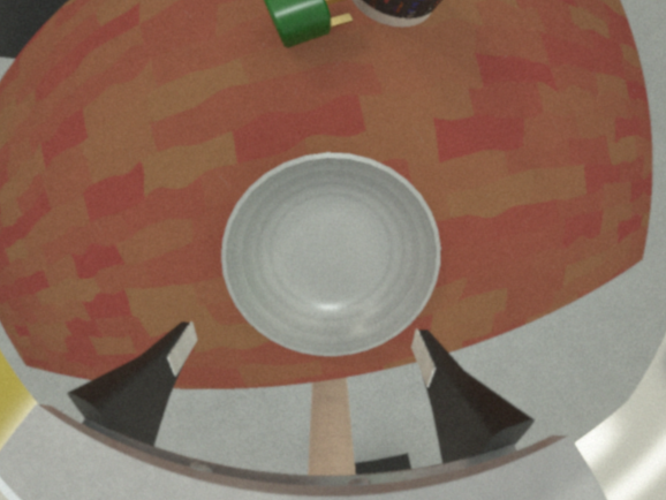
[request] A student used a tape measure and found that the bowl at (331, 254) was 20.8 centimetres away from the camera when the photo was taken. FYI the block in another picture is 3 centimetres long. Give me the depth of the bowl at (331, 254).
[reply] 20.8 centimetres.
